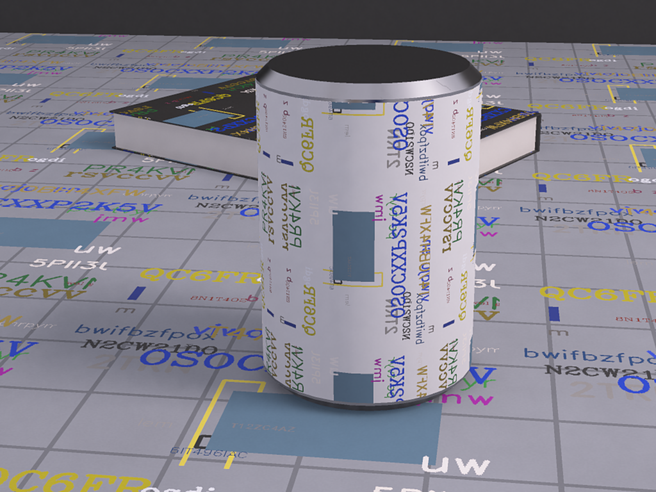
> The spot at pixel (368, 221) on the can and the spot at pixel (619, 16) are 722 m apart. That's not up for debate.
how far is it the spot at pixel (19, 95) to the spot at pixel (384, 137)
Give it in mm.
554 mm
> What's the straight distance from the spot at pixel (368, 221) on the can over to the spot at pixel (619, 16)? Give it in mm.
That 722 m doesn't fit this picture. I'd estimate 722 mm.
